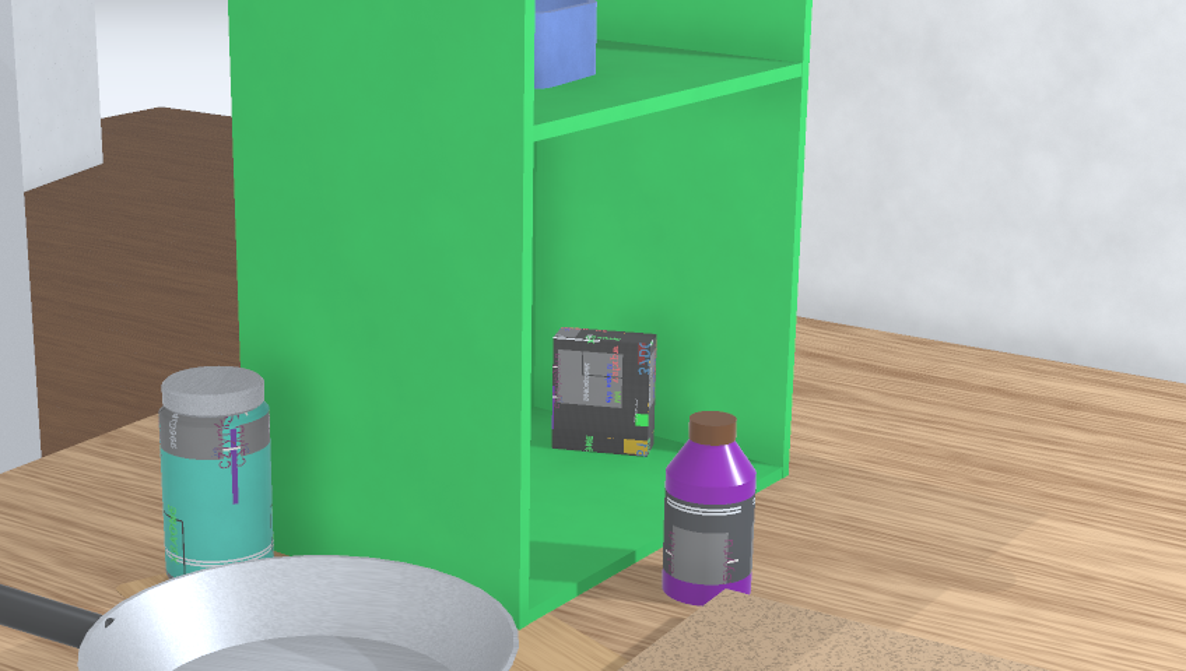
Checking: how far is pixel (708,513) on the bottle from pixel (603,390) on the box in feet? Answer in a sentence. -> The direct distance between pixel (708,513) on the bottle and pixel (603,390) on the box works out to 0.9 feet.
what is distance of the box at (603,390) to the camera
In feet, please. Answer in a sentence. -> In camera coordinates, the box at (603,390) has a depth of 4.8 feet.
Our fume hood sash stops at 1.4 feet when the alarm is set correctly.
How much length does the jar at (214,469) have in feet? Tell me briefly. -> Along its longest axis, the jar at (214,469) measures 0.4 feet.
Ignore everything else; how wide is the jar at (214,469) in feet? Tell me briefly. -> The jar at (214,469) measures 0.2 feet across.
